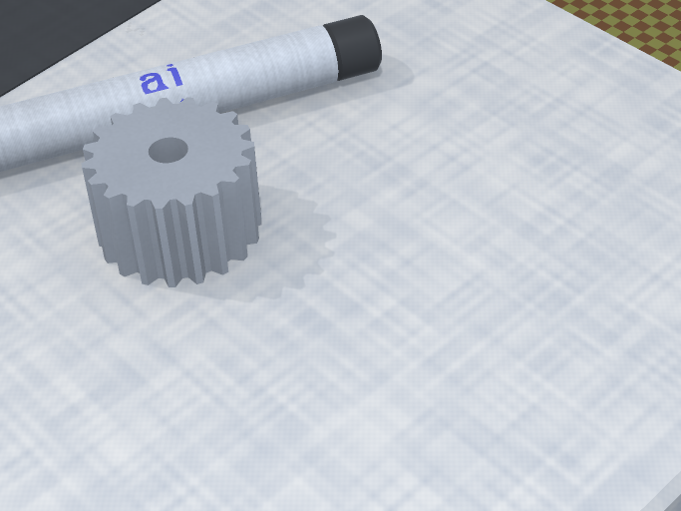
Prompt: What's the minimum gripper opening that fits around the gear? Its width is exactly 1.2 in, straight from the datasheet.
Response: 1.2 in

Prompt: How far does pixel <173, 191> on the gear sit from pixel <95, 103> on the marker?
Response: 1.7 in

